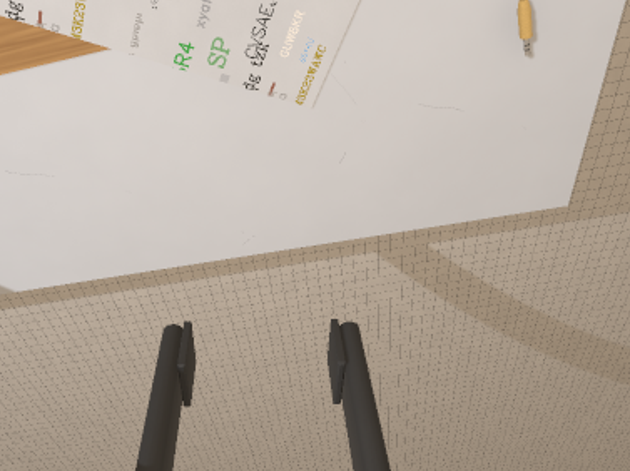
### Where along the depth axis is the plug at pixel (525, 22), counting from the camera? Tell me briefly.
Roughly 33.9 centimetres from the viewpoint.

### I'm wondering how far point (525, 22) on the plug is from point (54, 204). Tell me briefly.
Around 36.1 centimetres.

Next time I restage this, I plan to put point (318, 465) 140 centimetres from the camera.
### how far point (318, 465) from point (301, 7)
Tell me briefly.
It's about 264.3 centimetres.

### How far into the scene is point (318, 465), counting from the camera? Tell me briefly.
263.1 centimetres.

